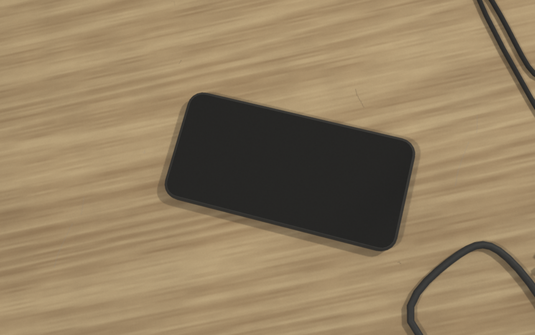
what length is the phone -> 15.6 cm or so.
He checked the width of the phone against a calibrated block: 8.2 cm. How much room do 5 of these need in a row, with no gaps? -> Going by the figure you gave, it's 41 cm.
